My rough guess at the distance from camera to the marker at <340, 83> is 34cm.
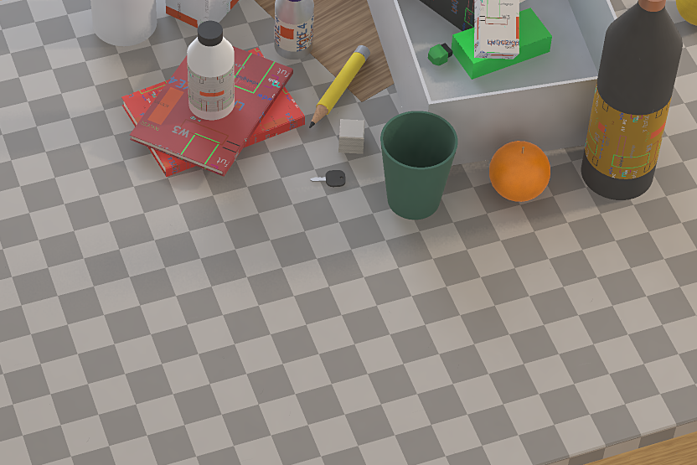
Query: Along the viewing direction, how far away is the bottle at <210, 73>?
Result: 258cm.
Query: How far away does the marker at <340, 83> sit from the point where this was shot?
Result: 270cm, roughly.
